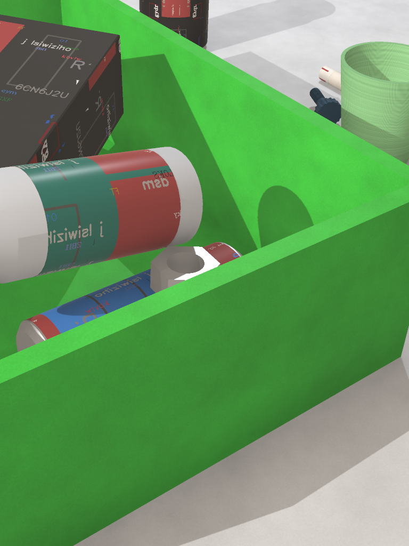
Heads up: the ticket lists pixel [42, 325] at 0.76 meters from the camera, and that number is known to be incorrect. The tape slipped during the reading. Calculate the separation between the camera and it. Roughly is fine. 0.41 meters
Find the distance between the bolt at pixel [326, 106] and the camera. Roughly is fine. 0.7 meters
